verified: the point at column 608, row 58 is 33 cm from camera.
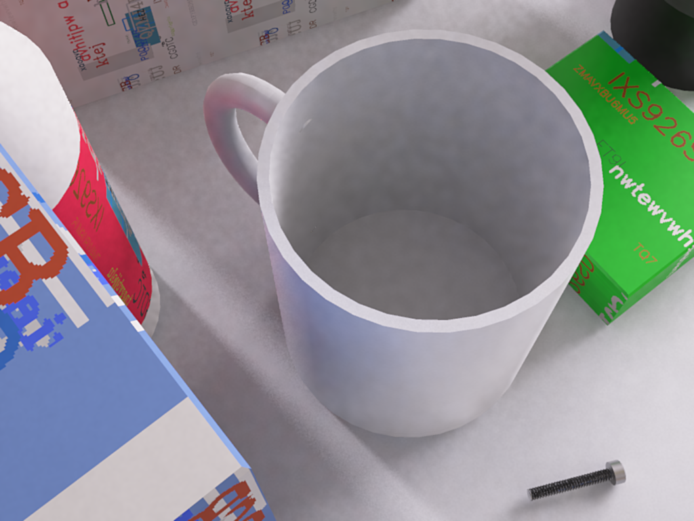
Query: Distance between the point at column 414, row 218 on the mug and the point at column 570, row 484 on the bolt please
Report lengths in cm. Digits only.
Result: 10
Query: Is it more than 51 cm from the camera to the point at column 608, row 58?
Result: No.
